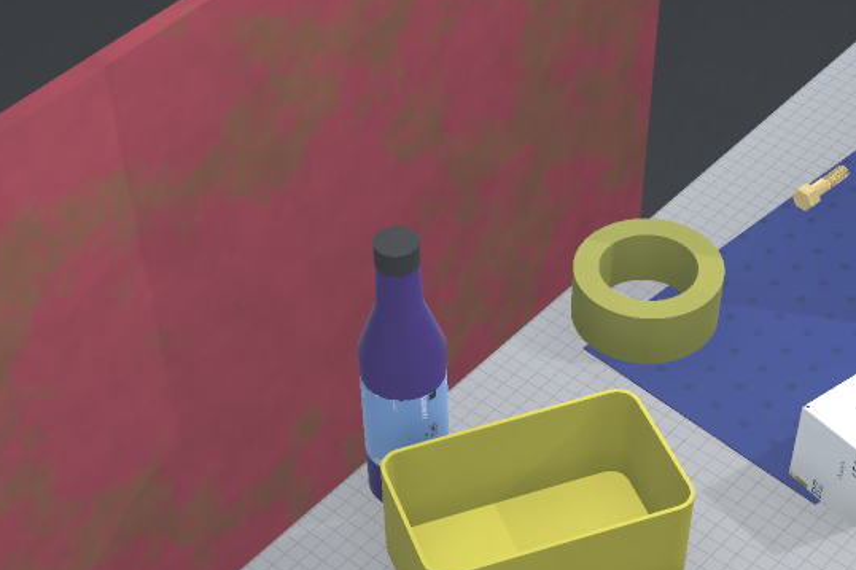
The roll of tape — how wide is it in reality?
roughly 10.9cm

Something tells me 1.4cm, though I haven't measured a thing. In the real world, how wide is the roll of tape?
roughly 10.9cm

